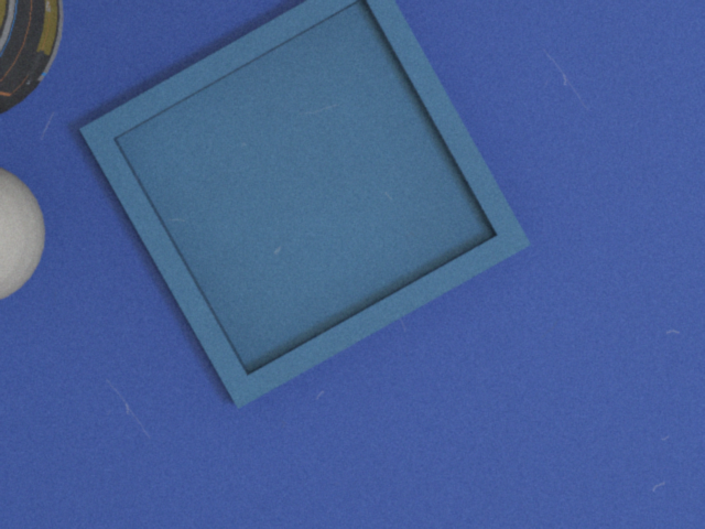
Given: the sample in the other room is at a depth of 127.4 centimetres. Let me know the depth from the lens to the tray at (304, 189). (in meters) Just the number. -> 0.644
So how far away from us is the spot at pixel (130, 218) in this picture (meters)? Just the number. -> 0.634
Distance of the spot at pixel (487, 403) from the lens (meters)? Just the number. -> 0.65
